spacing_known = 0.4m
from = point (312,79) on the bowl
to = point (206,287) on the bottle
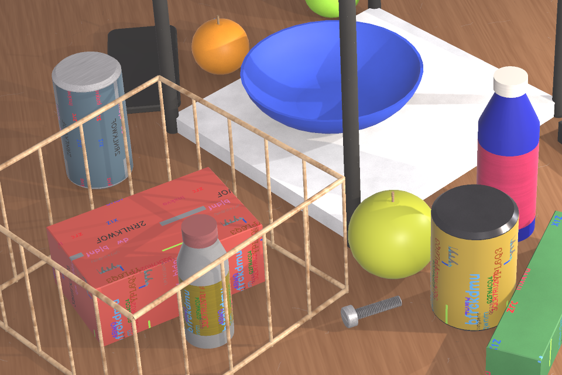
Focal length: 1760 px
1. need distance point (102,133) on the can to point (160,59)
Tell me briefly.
0.1m
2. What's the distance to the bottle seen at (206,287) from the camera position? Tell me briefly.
The camera is 1.5m from the bottle seen at (206,287).
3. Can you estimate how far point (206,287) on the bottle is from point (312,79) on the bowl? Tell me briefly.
Straight line: 0.4m.
